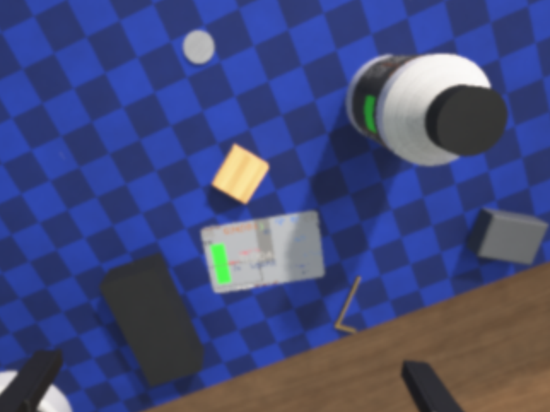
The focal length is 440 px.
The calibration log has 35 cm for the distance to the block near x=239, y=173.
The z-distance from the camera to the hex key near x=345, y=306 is 41 cm.
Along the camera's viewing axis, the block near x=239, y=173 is 35 cm out.
